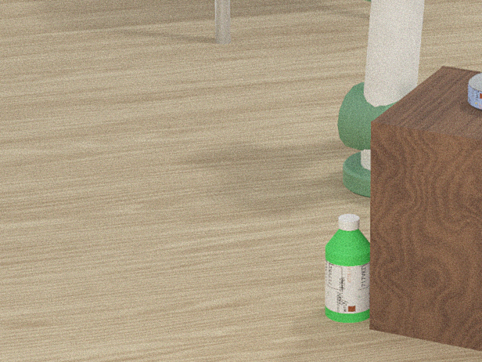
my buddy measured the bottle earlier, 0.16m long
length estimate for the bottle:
0.16m
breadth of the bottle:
0.06m
